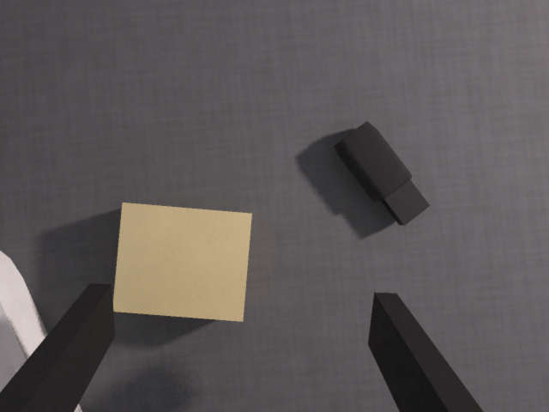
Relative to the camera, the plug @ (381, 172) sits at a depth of 186 millimeters.
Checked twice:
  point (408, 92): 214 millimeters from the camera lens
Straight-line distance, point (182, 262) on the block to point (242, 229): 29 millimeters.
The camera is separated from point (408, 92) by 214 millimeters.
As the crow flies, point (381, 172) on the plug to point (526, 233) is 85 millimeters.
